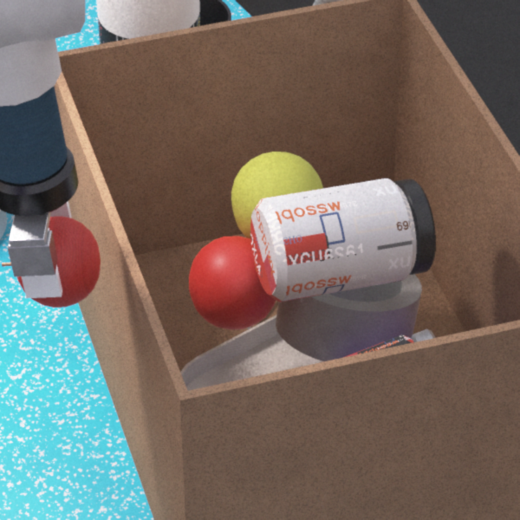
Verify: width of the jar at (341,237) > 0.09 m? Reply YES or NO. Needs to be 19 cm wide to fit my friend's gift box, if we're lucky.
NO
